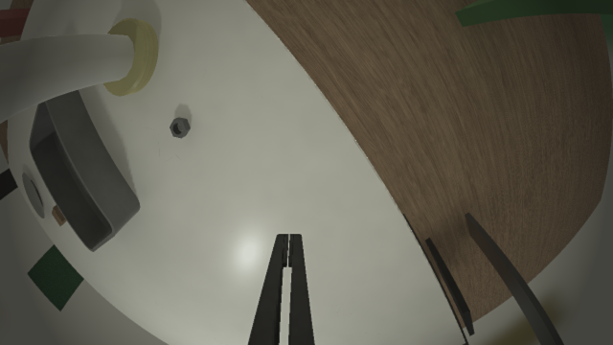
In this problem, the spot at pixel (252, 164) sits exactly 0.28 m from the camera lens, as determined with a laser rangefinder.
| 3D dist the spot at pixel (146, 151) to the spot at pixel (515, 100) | 2.357 m. |
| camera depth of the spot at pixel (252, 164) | 0.28 m. |
